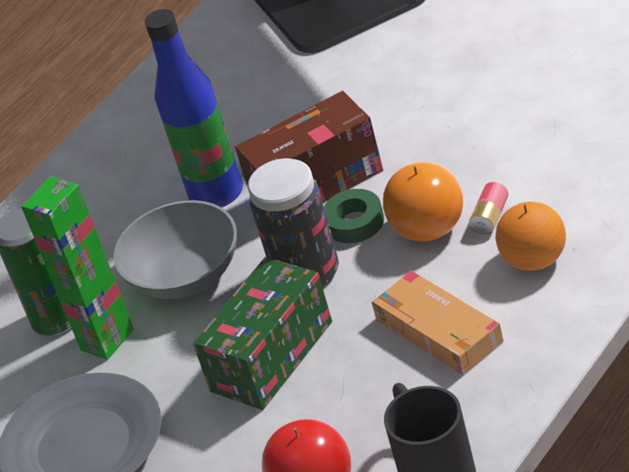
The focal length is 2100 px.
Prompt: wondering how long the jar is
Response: 0.11 m

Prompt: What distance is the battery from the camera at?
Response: 2.08 m

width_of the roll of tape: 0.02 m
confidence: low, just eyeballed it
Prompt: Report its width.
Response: 0.06 m

